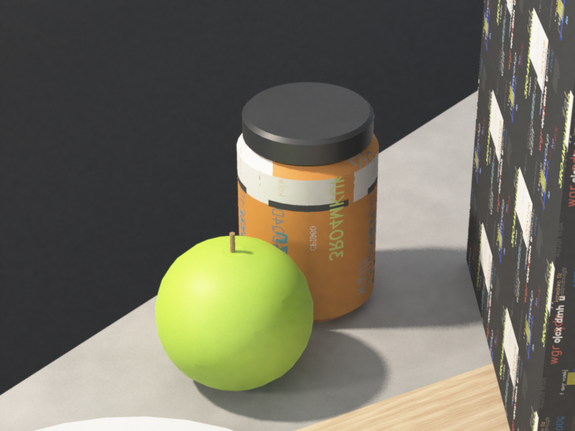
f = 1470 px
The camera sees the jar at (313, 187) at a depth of 0.716 metres.
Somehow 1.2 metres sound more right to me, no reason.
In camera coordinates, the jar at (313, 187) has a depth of 0.716 metres.
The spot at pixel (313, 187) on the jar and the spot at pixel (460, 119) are 0.266 metres apart.
